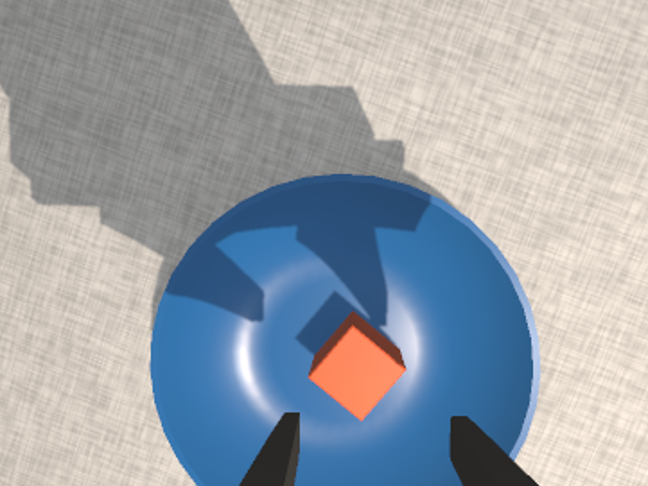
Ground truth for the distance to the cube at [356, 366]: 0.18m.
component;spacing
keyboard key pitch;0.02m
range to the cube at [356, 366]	0.18m
